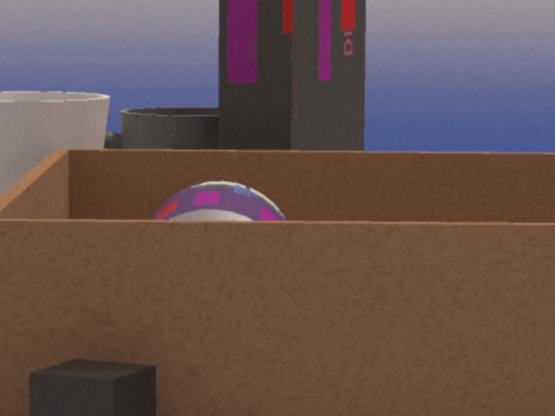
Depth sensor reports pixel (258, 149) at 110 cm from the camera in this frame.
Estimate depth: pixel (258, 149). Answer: 110 cm
